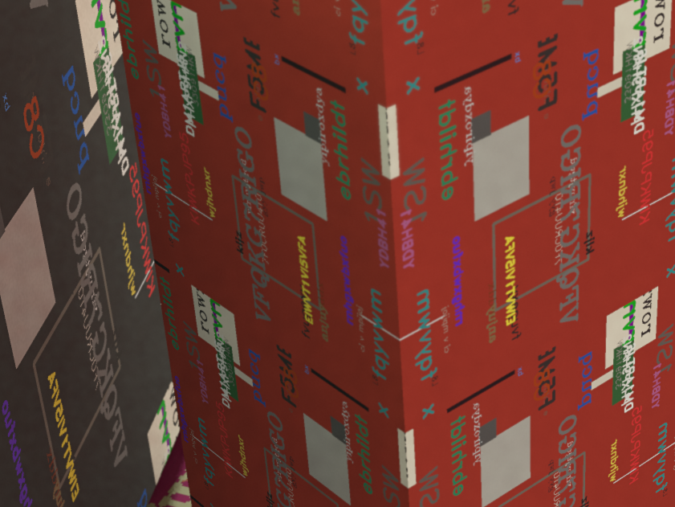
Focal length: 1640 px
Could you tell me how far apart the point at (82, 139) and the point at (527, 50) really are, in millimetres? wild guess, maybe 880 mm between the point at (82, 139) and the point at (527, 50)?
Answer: 141 mm
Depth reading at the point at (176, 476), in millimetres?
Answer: 414 mm
